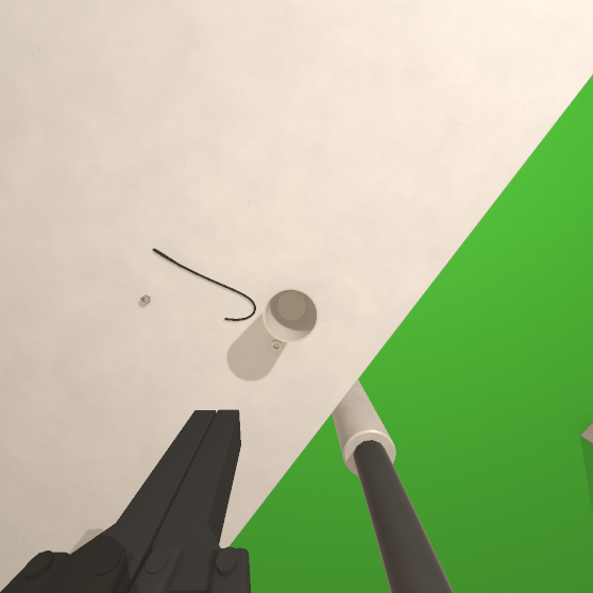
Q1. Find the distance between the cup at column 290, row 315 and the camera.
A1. about 41.5 cm

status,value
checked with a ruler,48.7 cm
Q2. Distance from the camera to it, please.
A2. 48.7 cm

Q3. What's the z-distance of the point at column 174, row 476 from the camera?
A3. about 9.3 cm

